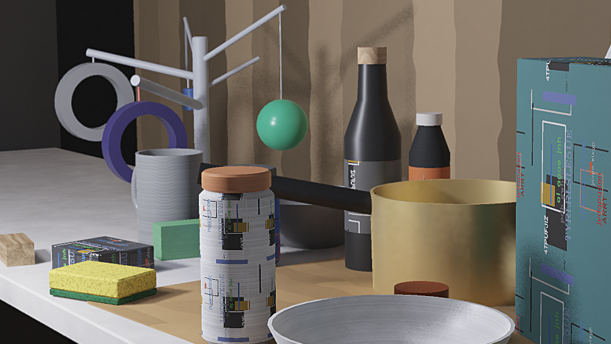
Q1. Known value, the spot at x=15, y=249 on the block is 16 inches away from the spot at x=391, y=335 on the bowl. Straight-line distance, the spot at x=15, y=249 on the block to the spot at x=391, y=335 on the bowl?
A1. 16 inches

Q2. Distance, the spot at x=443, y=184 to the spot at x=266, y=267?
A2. 10.3 inches

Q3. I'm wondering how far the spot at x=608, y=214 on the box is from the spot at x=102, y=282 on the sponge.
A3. 14.8 inches

